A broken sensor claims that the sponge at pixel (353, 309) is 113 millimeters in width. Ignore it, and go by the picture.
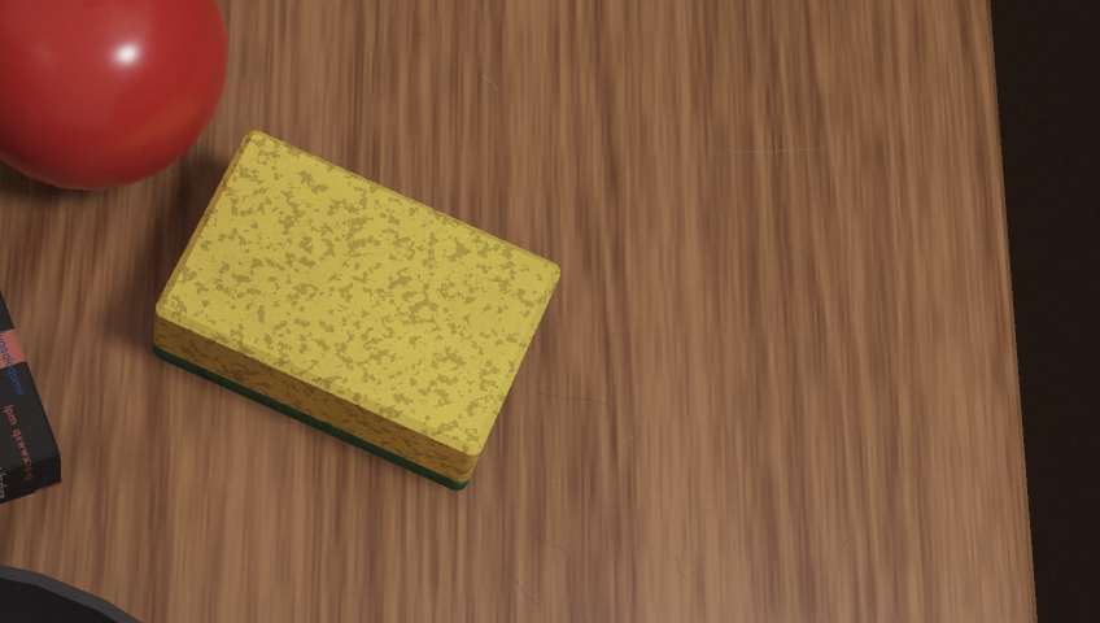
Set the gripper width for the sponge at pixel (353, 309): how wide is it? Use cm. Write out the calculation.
Distance: about 63.0 cm
Opposite edges: (192, 237), (513, 380)
Apparent span = sqrt((513 - 192)^2 + (380 - 237)^2) = 351 px
Focal length: about 2550 px
True span = distance * apparent span / focal length = 63.0 * 351 / 2550 = 8.7 cm
